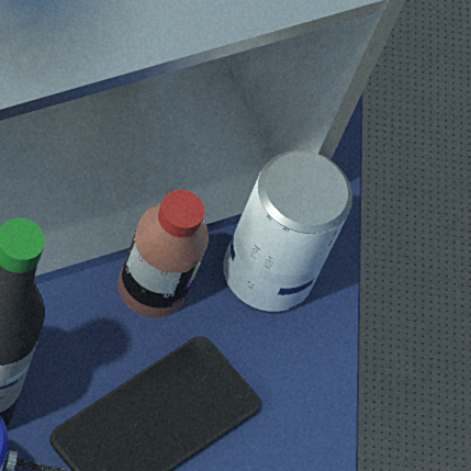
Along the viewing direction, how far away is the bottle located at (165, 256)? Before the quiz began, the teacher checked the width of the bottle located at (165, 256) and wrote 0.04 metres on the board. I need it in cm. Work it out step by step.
Real size ≈ 4.0 cm (given)
Edge pixels: (133, 240), (198, 266)
Apparent size = √((198 − 133)² + (266 − 240)²) = 70 px
Focal length ≈ 2930 px
Distance = focal length × real size / apparent size = 2930 × 4.0 / 70 = 167.4 cm
